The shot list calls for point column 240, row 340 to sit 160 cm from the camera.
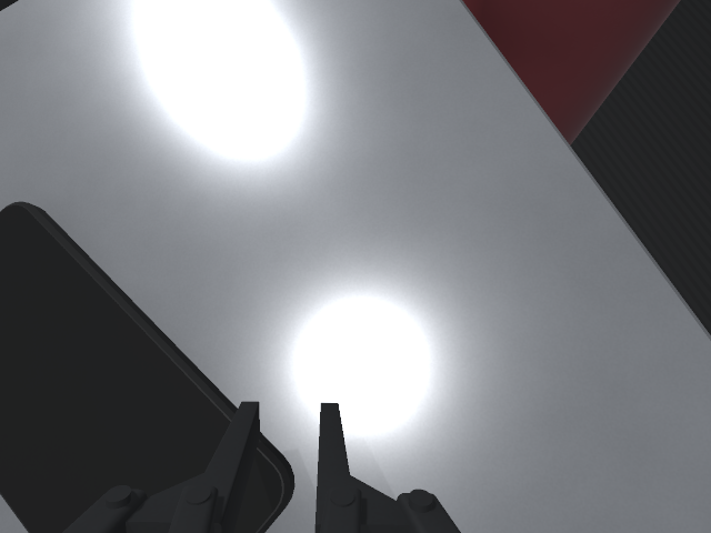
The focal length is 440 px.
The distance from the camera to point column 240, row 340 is 14.3 cm.
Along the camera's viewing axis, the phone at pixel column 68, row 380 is 13.8 cm out.
